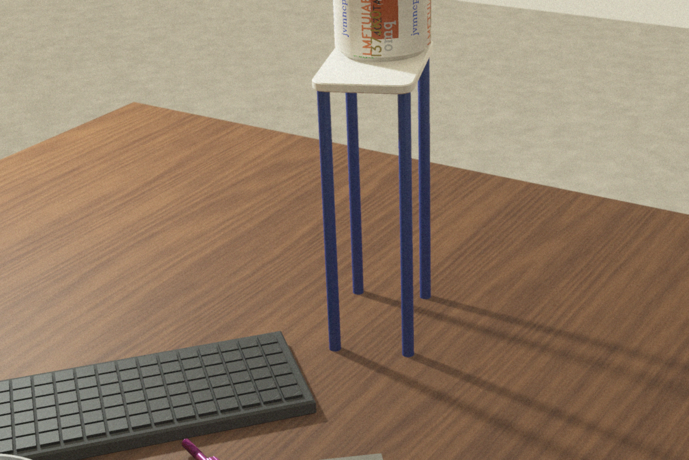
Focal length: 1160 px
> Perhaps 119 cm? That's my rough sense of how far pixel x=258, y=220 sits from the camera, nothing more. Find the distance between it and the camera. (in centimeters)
138.8 cm
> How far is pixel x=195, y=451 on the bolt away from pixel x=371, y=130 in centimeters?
308.9 cm
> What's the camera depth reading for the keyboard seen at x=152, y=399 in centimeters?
101.9 cm
